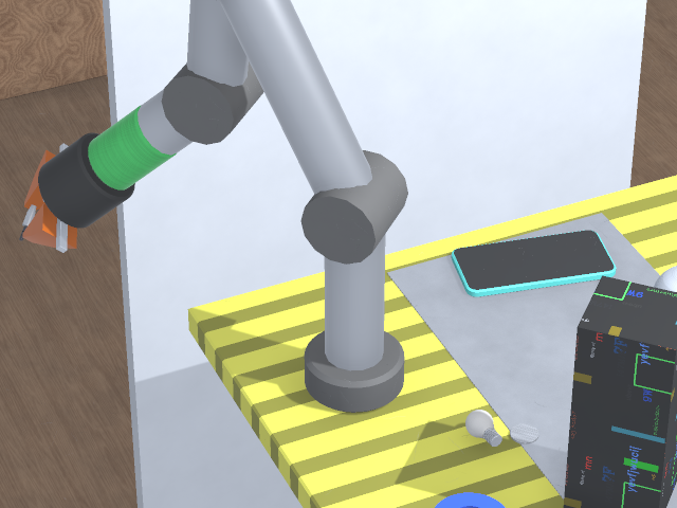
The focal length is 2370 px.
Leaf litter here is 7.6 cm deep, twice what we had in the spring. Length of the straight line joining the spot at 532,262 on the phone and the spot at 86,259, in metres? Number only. 1.3
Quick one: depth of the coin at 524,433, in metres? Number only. 2.02
